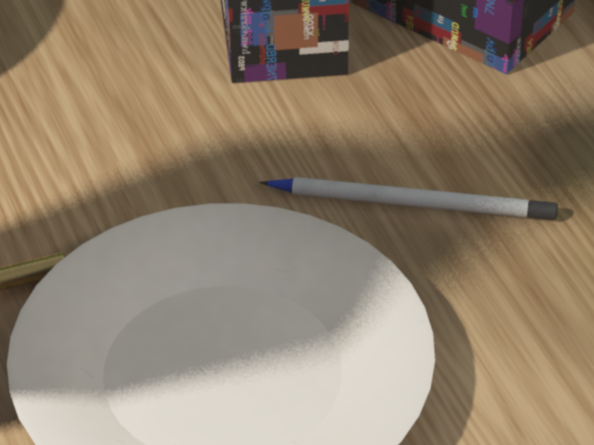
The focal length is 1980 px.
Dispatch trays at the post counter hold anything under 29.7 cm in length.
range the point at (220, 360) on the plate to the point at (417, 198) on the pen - 13 cm
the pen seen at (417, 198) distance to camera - 89.8 cm
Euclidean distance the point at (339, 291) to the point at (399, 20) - 20 cm
